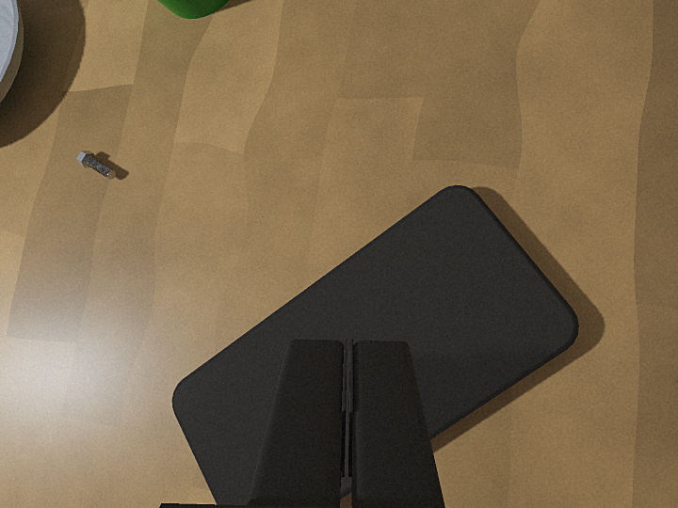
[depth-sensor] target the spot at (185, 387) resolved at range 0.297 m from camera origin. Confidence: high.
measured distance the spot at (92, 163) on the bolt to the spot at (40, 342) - 0.127 m
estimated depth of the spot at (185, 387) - 0.297 m
